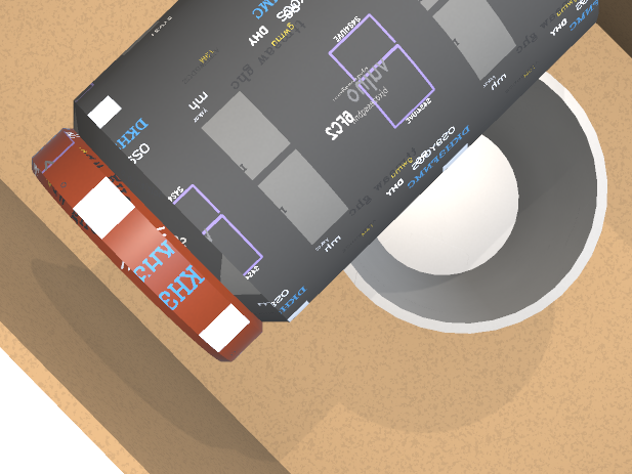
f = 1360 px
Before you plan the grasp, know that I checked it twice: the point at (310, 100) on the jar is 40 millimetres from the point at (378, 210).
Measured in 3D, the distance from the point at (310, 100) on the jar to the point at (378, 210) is 40 millimetres.
